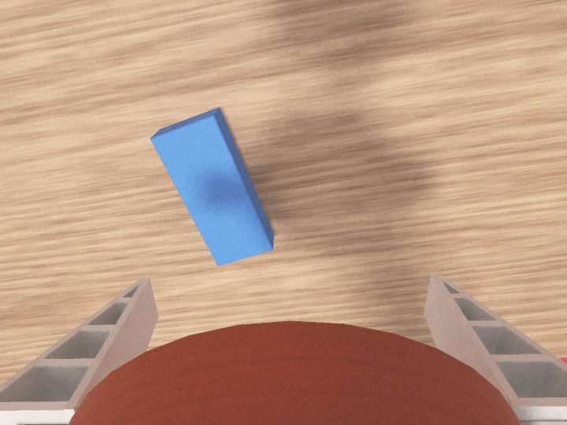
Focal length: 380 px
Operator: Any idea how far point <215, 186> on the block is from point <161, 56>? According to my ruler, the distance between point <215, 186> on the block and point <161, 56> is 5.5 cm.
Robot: 5.5 cm
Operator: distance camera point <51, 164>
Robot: about 17.3 cm
